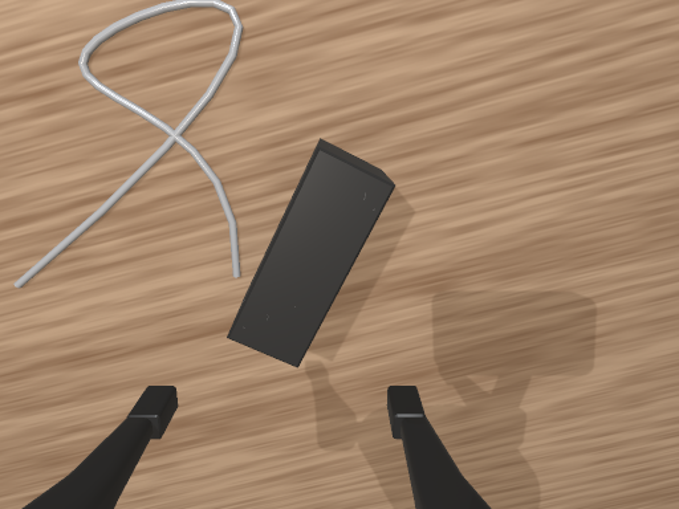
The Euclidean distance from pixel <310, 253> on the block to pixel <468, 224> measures 11.7cm.
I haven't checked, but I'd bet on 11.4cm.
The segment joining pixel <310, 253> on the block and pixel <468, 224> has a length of 11.7cm.
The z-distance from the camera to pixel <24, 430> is 33.2cm.
